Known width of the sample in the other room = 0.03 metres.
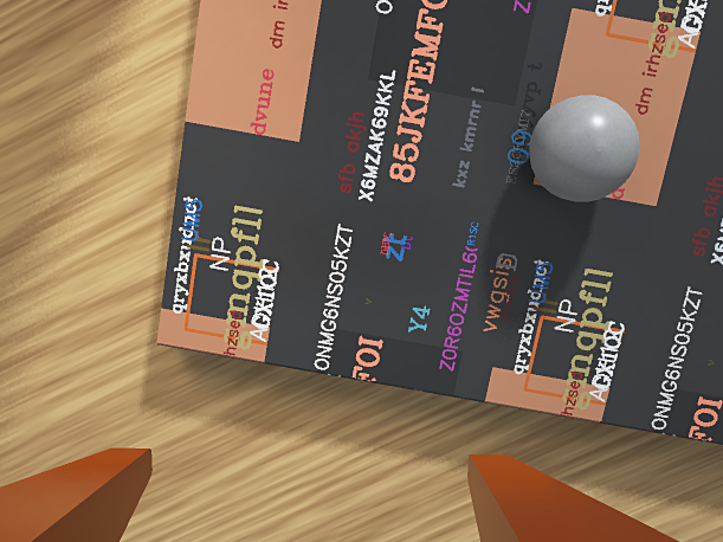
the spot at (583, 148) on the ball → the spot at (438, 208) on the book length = 0.05 metres
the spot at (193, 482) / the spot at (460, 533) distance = 0.11 metres
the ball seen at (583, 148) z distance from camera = 0.2 metres
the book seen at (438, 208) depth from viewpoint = 0.23 metres
